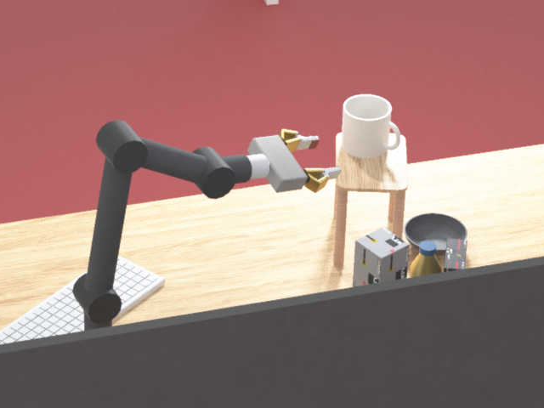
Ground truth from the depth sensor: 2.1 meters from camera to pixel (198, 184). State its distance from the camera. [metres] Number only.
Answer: 2.1
